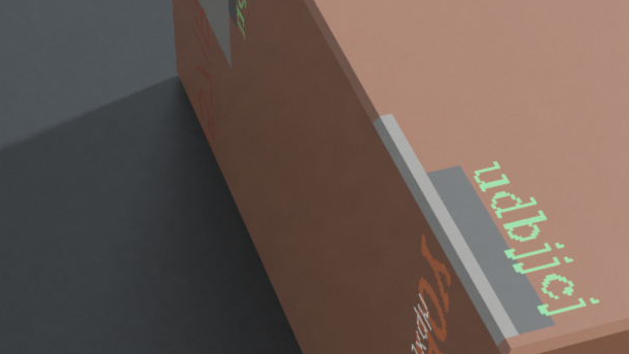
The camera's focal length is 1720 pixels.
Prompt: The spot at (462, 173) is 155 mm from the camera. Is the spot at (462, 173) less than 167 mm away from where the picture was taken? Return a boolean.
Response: True

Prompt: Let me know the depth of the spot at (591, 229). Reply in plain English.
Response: The camera is 150 mm from the spot at (591, 229).

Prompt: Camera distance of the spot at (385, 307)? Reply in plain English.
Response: The camera is 171 mm from the spot at (385, 307).

